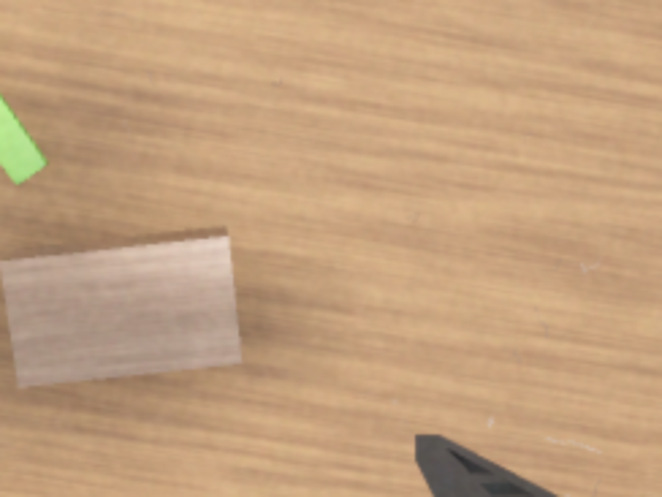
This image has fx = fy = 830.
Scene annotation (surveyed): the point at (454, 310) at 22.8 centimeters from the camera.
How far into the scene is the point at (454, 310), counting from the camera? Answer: 22.8 centimeters
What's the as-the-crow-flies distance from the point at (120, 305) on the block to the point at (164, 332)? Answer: 1.3 centimeters
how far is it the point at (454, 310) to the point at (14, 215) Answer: 11.9 centimeters
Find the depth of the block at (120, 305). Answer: 19.7 centimeters
